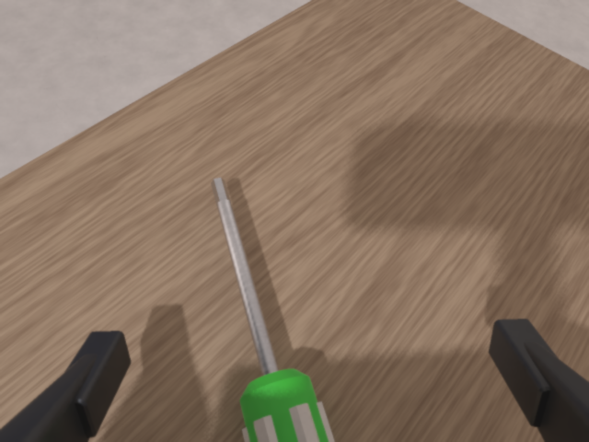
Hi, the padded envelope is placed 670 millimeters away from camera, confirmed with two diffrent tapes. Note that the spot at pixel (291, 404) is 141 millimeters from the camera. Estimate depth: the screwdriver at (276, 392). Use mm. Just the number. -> 142
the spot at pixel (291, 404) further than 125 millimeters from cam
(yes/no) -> yes
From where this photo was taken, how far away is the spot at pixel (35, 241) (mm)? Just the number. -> 193
